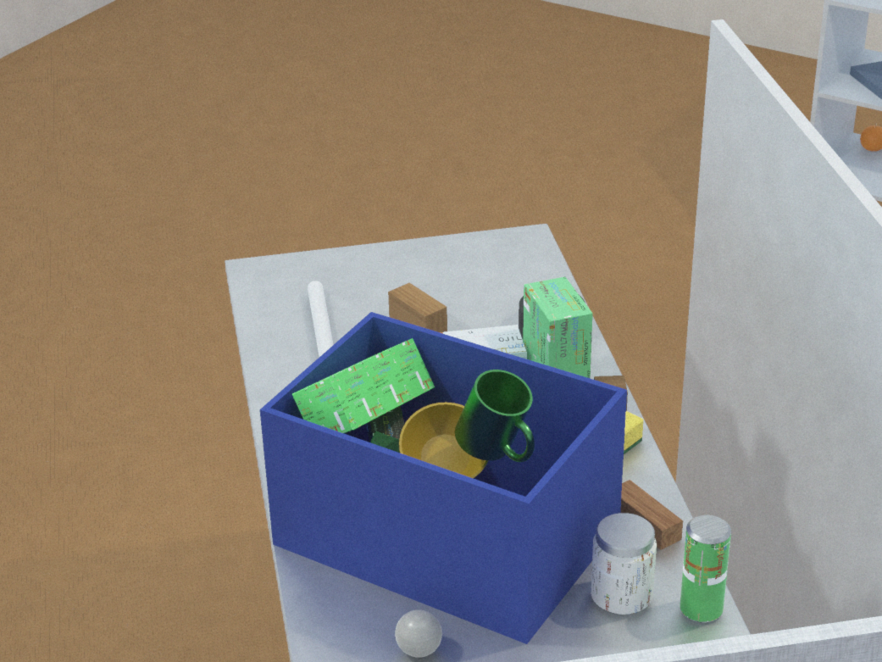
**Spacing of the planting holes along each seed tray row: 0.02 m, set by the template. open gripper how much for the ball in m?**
0.06 m.

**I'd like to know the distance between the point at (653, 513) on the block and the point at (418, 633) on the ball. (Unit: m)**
0.39 m.

